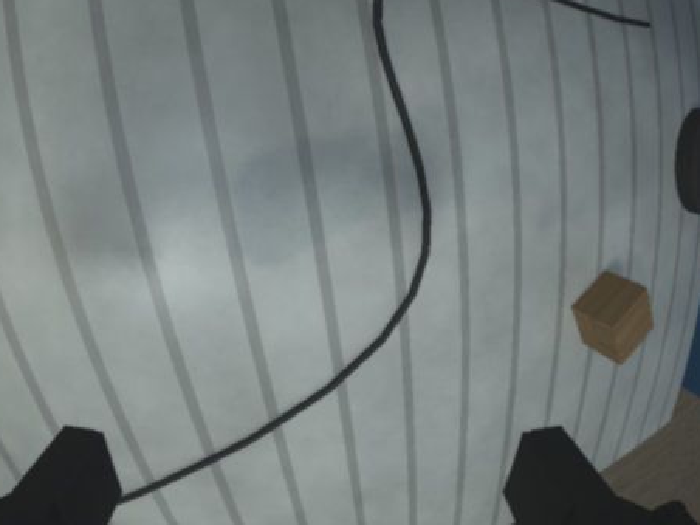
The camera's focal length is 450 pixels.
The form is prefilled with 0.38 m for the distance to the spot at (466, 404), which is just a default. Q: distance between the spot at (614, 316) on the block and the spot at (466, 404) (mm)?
110mm

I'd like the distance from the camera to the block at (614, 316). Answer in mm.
254mm

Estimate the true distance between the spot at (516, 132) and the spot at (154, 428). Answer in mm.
247mm

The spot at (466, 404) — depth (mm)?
274mm

